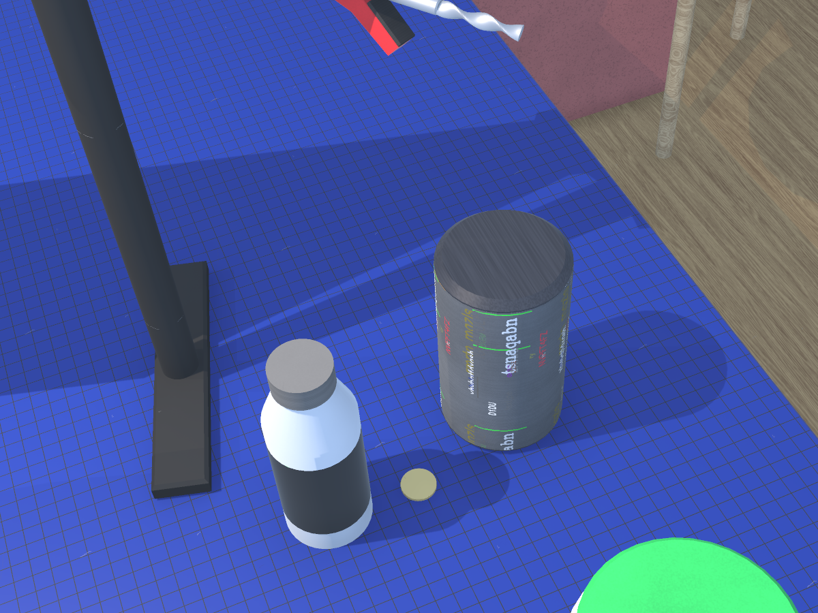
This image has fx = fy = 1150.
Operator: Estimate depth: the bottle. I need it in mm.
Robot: 514
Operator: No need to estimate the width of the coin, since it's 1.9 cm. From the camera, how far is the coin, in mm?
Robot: 616
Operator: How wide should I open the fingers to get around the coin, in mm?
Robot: 19
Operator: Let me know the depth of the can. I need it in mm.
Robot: 544
